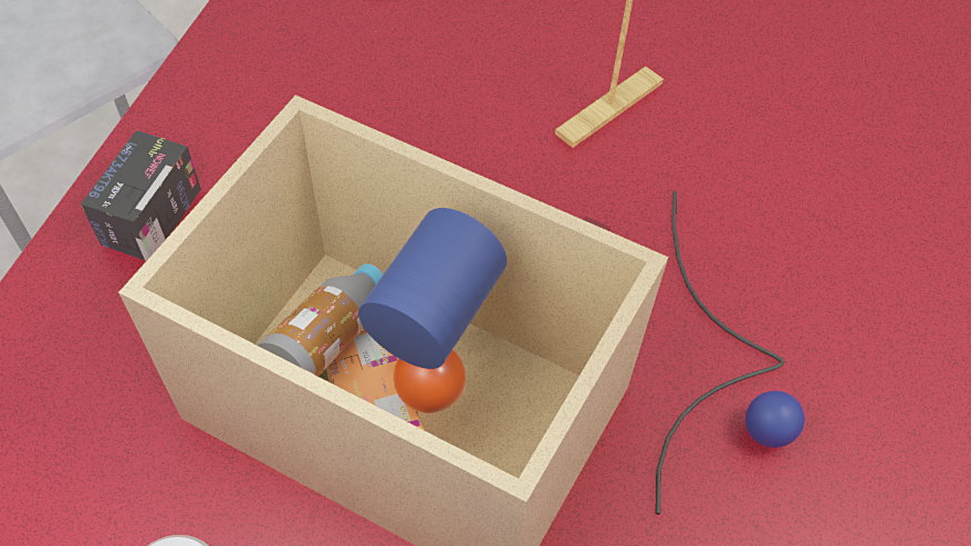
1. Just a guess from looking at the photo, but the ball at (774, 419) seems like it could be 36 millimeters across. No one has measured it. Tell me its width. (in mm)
55
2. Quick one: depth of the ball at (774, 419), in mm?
963
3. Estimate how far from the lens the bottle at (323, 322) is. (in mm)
900
